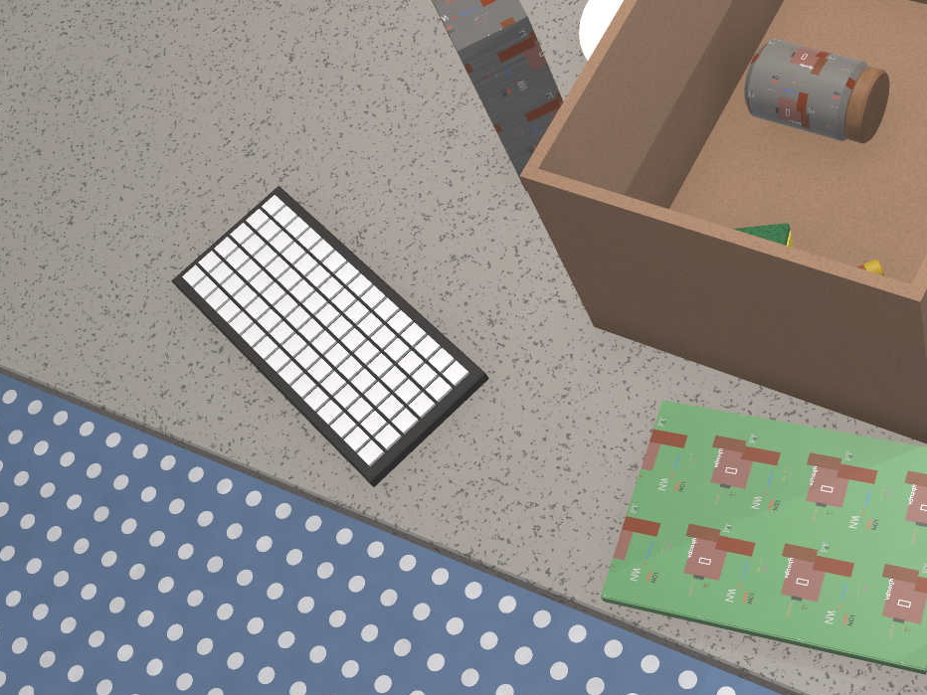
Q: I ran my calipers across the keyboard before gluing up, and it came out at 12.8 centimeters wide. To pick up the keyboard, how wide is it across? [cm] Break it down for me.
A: Actual size = 12.8 cm, as given
So the width is 12.8 cm.
